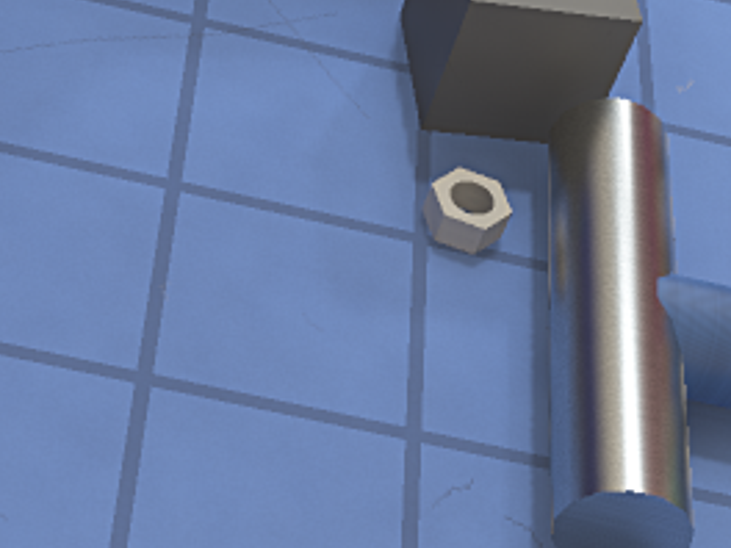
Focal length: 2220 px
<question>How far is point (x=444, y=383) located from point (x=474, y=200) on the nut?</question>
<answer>around 0.052 m</answer>
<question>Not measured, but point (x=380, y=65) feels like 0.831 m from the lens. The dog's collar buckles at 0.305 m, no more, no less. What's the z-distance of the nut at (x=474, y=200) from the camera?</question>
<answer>around 0.493 m</answer>
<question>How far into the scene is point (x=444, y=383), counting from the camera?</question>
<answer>around 0.459 m</answer>
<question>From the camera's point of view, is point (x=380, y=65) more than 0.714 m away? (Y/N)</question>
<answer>N</answer>
